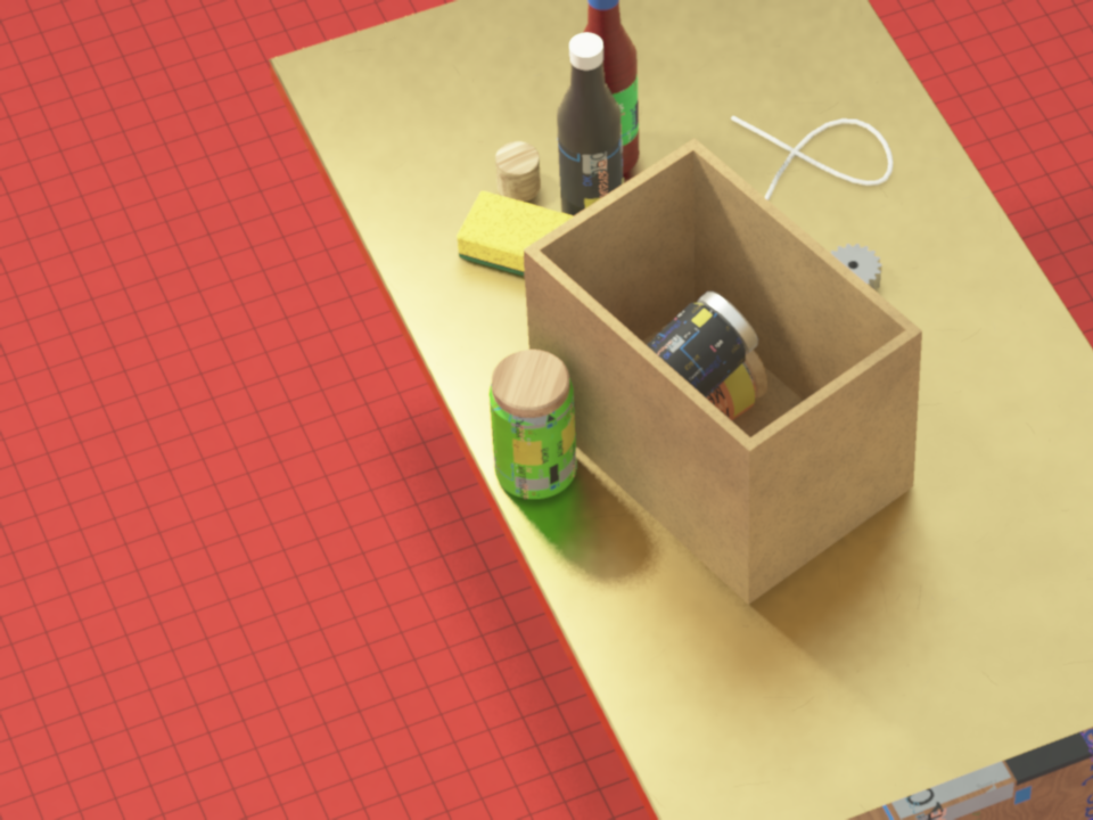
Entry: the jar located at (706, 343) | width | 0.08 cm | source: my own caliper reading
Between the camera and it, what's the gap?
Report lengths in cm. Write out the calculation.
0.08 cm can't be right, so I'll go by the picture.
Physical size ≈ 7.7 cm
Edges: (676, 371), (737, 311)
Size in pixels = √((737 − 676)² + (371 − 311)²) = 86 px
Focal length ≈ 4160 px
Depth = focal length × physical size / size in pixels = 4160 × 7.7 / 86 = 372.5 cm
